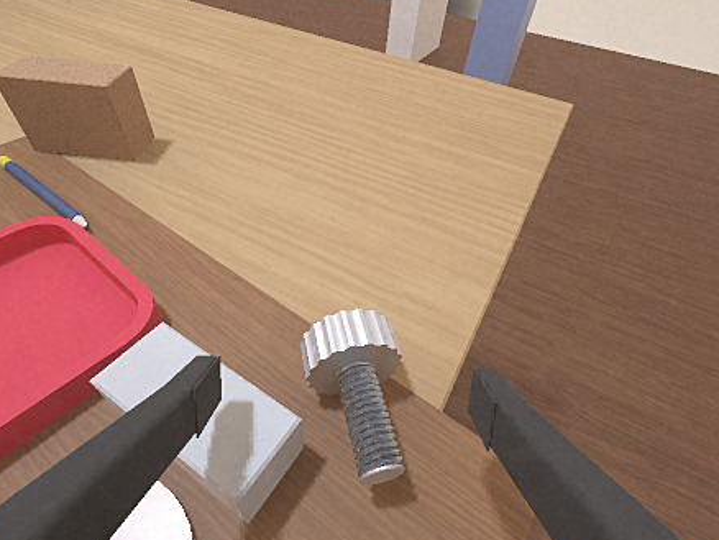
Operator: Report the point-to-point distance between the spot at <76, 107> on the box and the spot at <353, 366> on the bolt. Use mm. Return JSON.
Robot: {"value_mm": 305}
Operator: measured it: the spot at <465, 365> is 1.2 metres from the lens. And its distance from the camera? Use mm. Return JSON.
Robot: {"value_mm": 1200}
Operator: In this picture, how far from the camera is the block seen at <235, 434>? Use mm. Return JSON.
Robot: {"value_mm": 152}
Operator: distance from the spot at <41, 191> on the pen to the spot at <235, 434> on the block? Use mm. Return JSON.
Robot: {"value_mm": 256}
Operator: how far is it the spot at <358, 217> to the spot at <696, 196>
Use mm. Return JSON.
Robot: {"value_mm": 2365}
